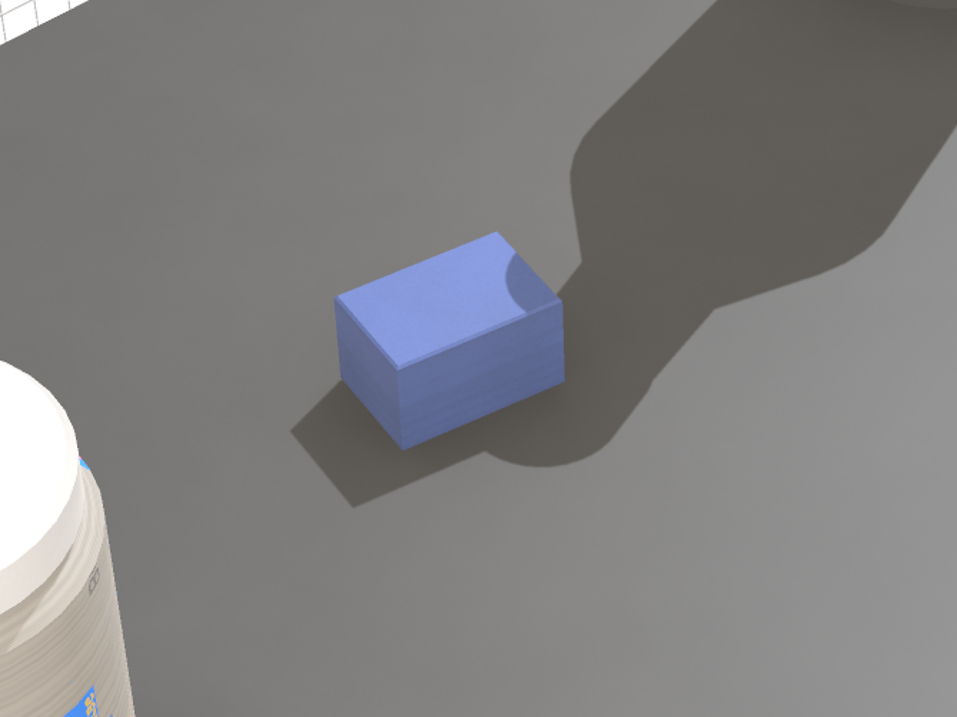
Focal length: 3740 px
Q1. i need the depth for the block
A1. approx. 90.8 cm

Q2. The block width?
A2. approx. 4.1 cm

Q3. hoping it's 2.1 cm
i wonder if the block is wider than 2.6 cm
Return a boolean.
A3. true

